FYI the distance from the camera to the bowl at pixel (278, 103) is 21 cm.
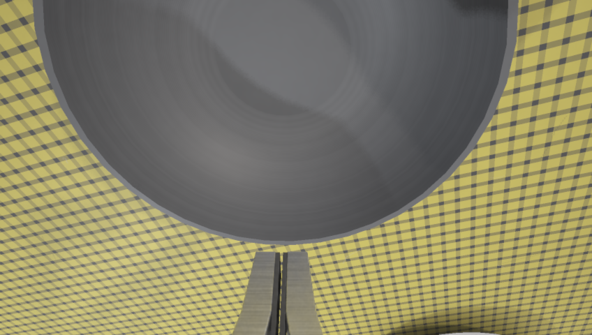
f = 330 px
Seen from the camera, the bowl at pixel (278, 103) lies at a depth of 21 cm.
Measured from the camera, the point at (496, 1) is 12.9 cm away.
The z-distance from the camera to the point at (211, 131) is 21.2 cm.
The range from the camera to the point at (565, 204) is 26.5 cm.
